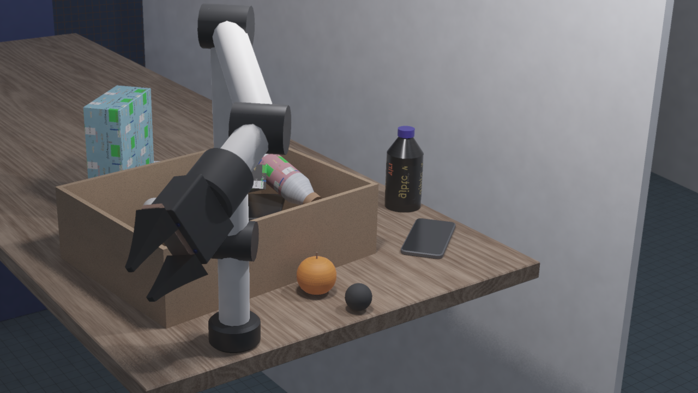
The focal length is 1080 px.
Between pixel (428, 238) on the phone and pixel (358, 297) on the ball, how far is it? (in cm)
28.6
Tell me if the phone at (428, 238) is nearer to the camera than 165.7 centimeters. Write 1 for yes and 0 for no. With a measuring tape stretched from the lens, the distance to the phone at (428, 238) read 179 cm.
0
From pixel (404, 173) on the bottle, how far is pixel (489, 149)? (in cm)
28.8
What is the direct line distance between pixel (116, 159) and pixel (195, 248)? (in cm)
79.1
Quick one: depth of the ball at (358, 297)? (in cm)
154
